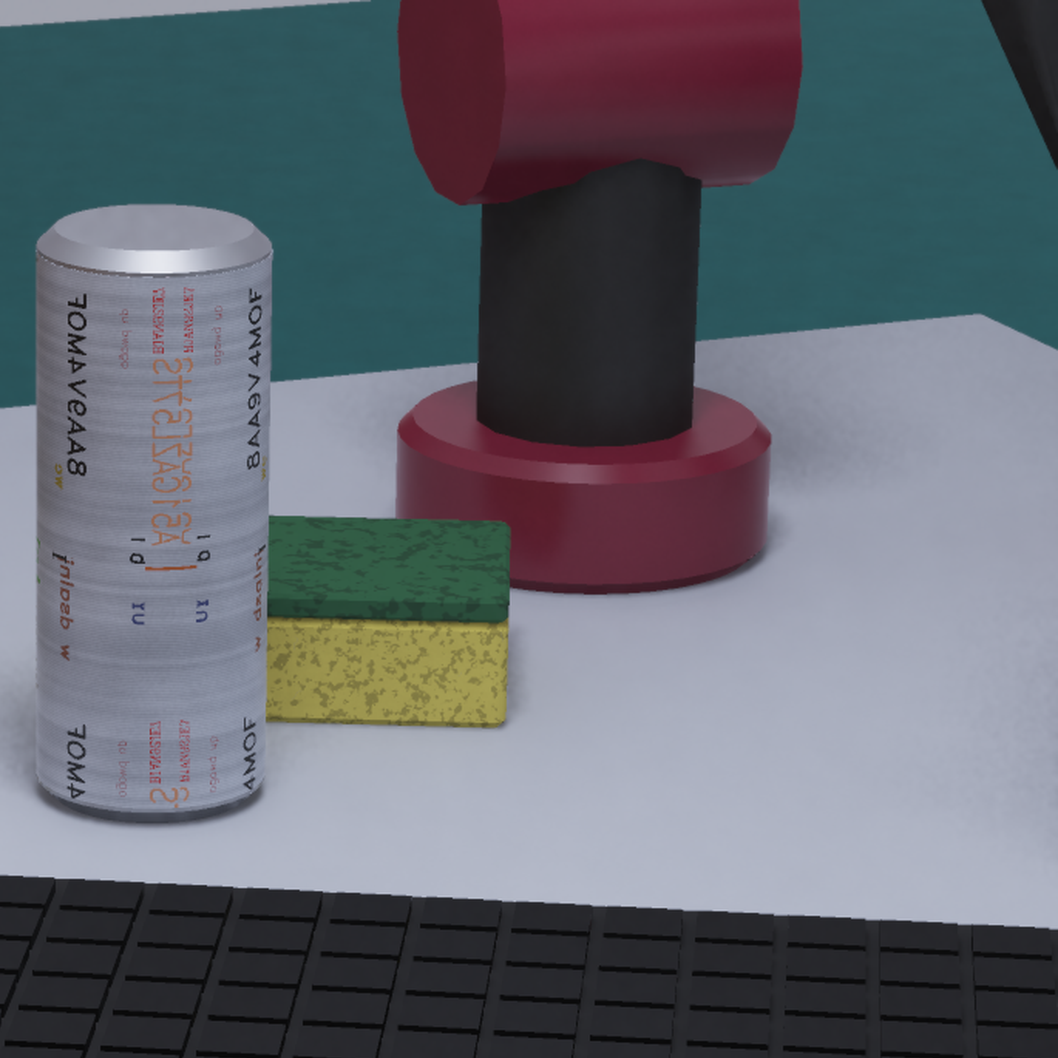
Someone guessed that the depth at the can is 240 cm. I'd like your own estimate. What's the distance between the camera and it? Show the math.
True span ≈ 14.0 cm
Opposite edges: (153, 204), (153, 822)
Span in pixels = 822 - 204 = 618 px
Focal length ≈ 5370 px
Distance = focal length * true span / span in pixels = 5370 * 14.0 / 618 = 121.7 cm
